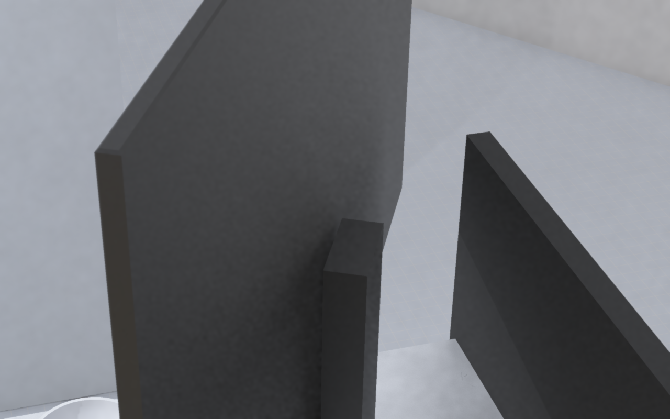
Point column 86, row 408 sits 102 cm from the camera.
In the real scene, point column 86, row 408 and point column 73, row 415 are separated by 1.2 cm, point to point.
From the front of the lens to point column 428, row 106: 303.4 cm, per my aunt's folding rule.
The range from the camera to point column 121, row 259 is 38.6 cm.
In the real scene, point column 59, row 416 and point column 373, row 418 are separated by 30.1 cm, point to point.
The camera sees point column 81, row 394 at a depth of 214.1 cm.
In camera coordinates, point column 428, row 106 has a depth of 303.4 cm.
